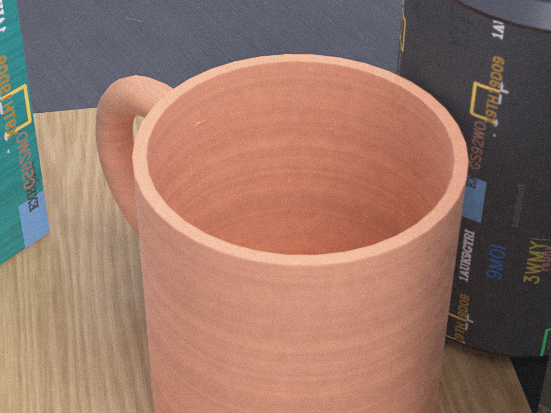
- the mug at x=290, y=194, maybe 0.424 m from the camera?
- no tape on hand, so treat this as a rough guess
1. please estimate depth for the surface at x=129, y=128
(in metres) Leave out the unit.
0.345
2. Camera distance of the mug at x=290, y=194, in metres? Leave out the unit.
0.344
